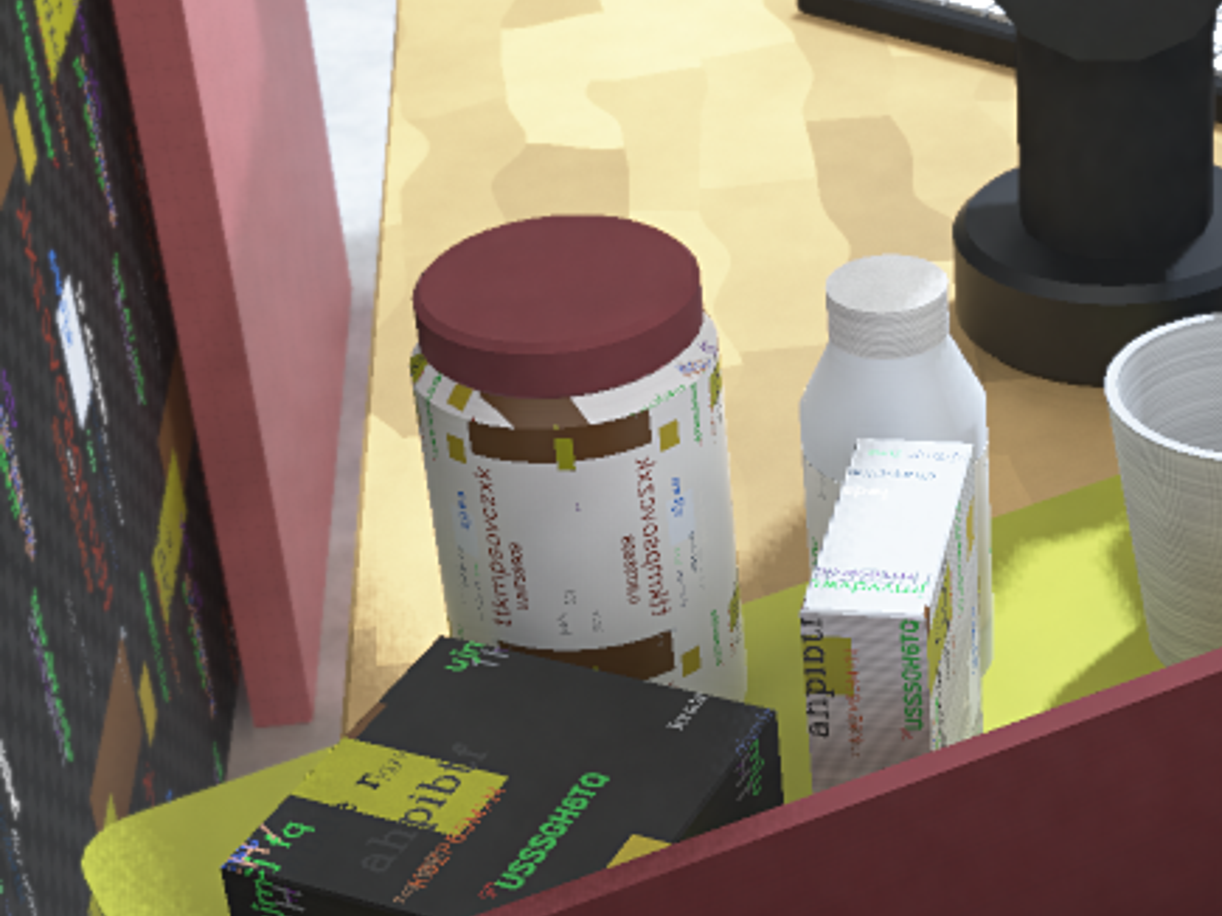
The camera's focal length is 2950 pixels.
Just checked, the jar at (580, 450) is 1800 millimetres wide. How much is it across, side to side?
That 1800 millimetres doesn't fit this picture. I'd estimate 71 millimetres.
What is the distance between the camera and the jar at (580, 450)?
about 679 millimetres
